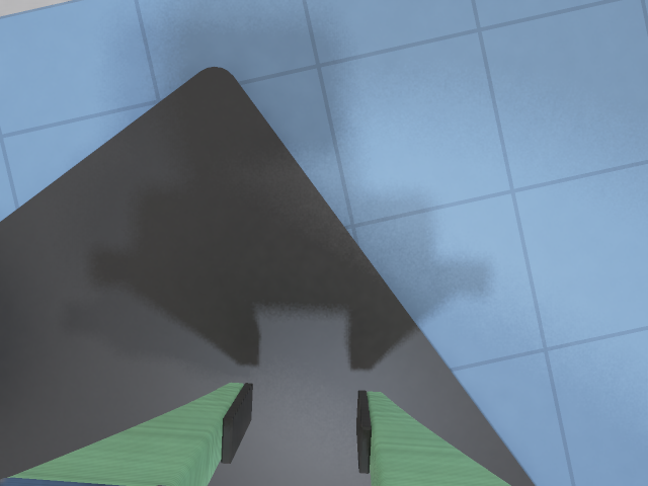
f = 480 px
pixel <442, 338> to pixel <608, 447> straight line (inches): 2.7
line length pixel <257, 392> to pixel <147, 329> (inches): 1.7
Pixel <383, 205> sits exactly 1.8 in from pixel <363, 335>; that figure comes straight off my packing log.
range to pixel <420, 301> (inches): 6.7
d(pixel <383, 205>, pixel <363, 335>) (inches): 1.8
